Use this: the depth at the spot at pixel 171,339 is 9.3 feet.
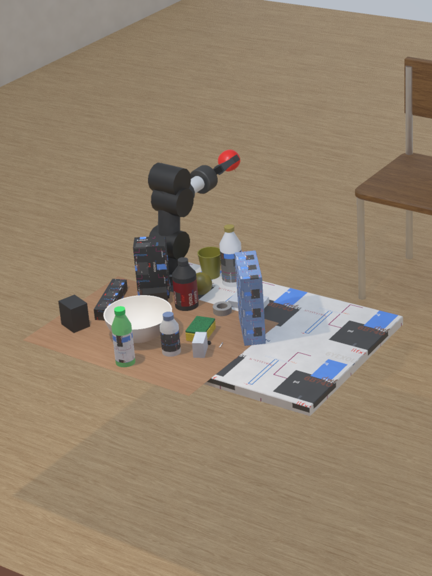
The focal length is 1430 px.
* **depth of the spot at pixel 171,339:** 9.3 feet
